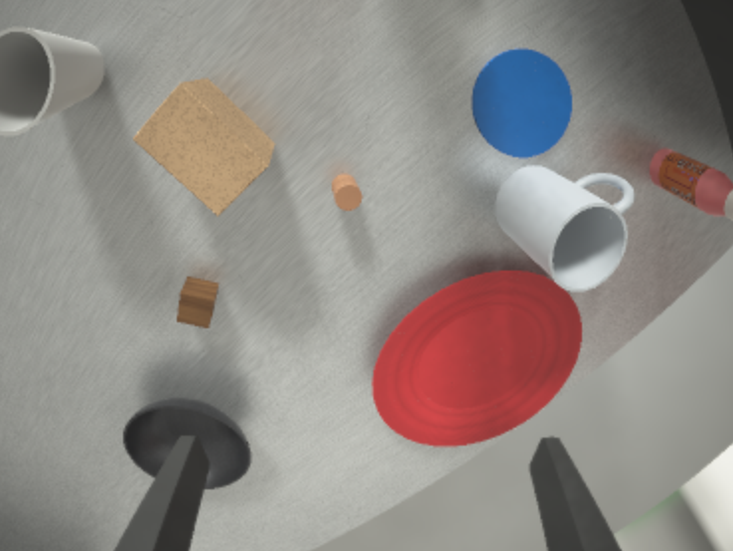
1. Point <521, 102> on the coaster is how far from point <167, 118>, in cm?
around 27.3 cm
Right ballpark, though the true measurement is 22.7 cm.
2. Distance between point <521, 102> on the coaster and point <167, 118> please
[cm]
22.7 cm
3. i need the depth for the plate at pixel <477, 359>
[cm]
around 37.9 cm
